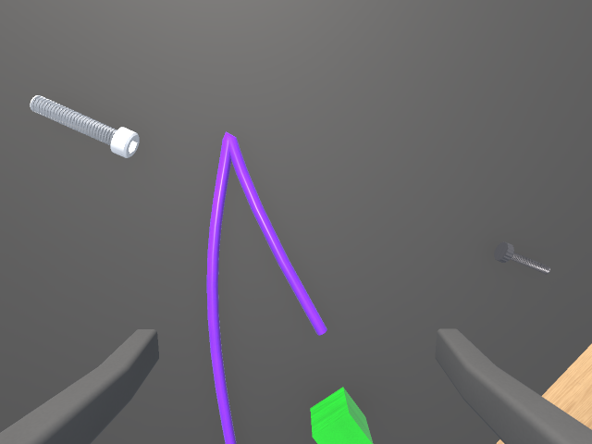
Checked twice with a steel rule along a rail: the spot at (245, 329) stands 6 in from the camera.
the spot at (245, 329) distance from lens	6 in
